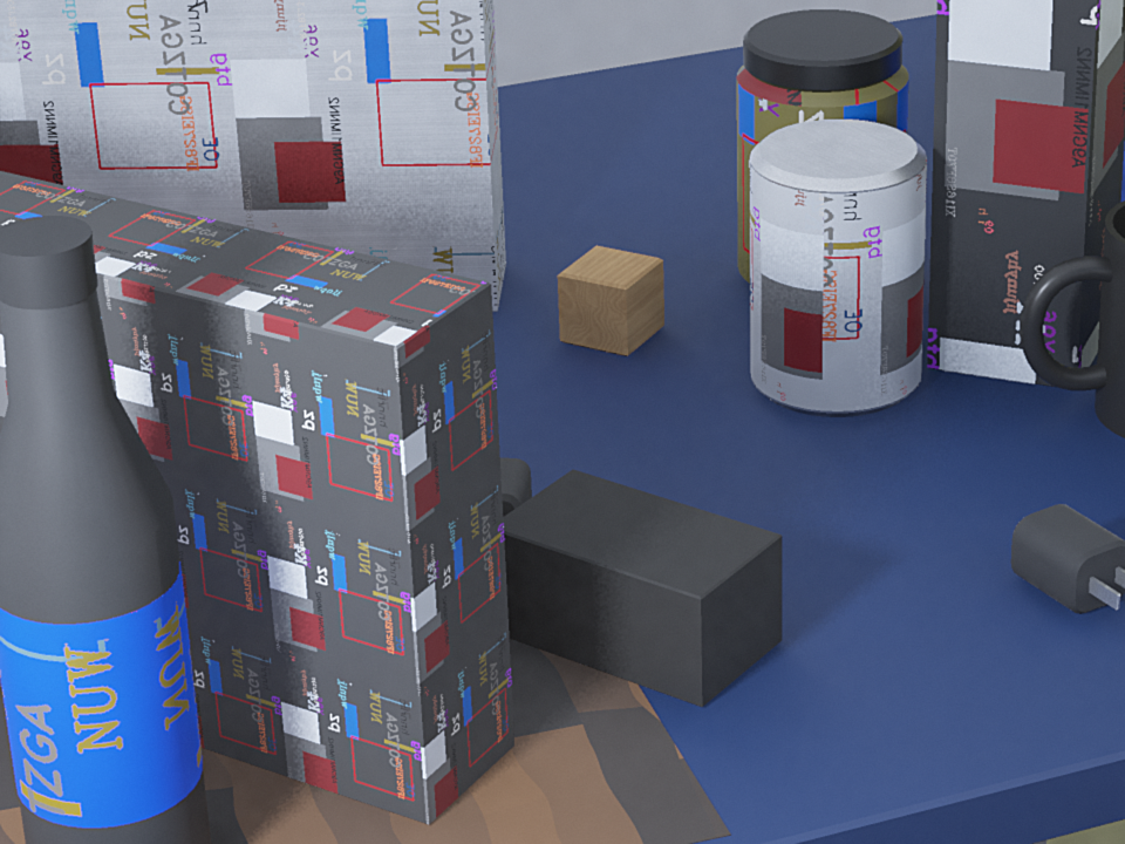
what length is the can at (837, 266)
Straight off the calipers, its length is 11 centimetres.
11 centimetres
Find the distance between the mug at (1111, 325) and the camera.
103.3 centimetres
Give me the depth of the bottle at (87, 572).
75.4 centimetres
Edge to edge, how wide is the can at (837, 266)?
6.3 centimetres
